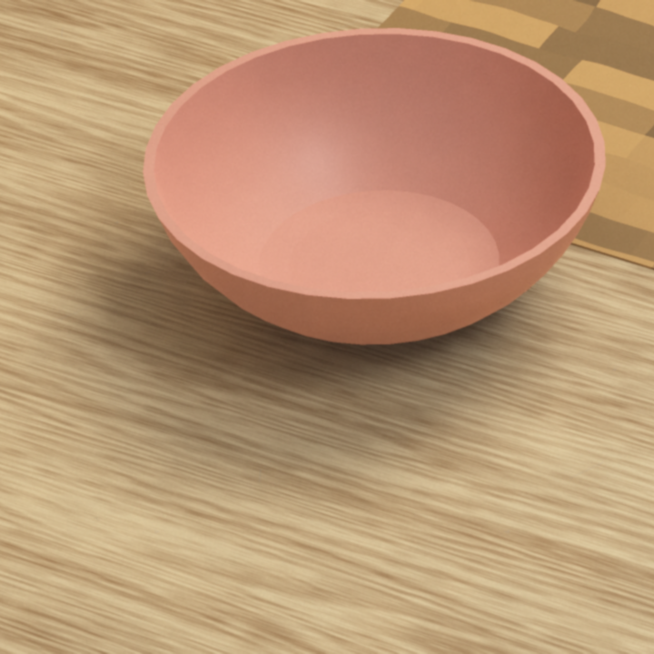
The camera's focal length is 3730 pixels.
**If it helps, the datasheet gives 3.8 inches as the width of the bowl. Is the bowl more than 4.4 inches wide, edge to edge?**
no

